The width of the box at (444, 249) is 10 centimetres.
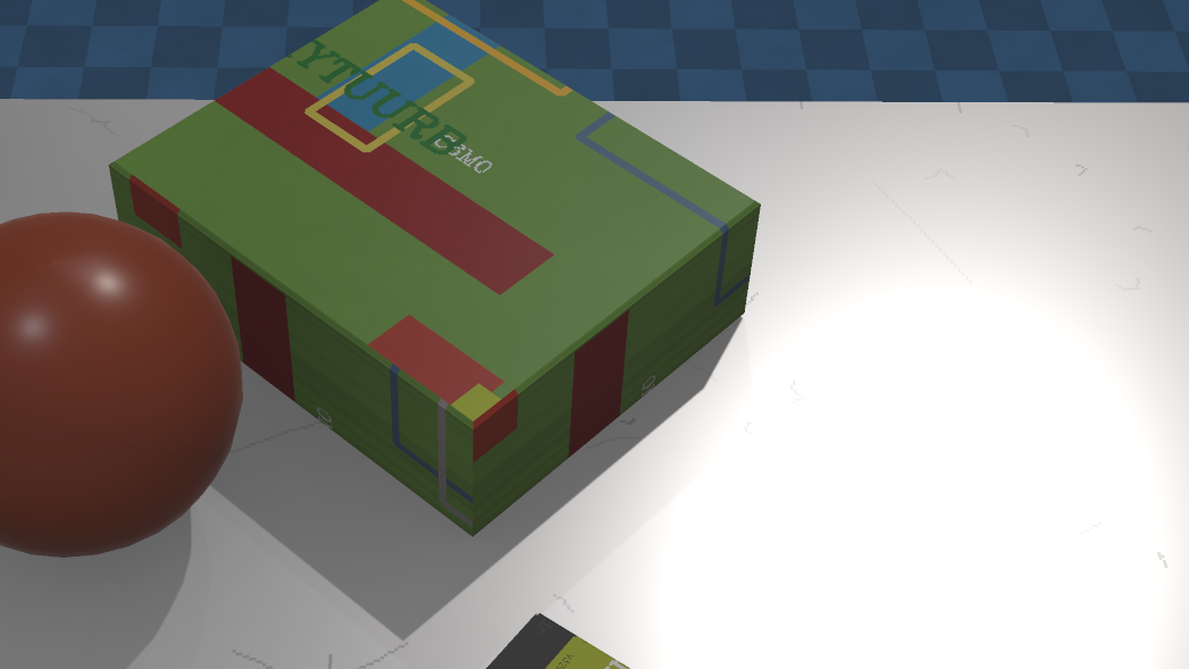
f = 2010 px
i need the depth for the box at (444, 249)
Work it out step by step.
True span = 10.0 cm, as given
Edge pixels: (266, 378), (587, 99)
Span in the image = √((587 − 266)² + (378 − 99)²) = 425 px
Depth = focal length × true span ÷ span in the image = 2010 × 10.0 ÷ 425 = 47.3 cm
